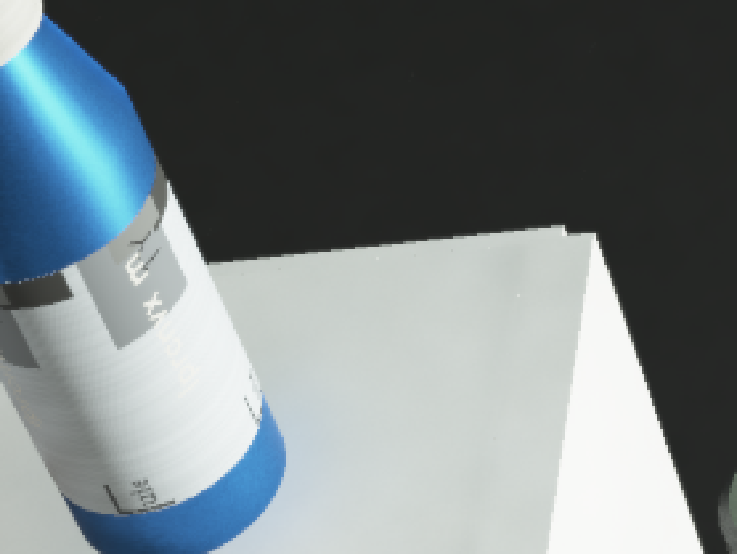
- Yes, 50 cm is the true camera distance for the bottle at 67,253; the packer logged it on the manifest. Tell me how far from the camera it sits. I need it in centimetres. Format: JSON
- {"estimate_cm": 50}
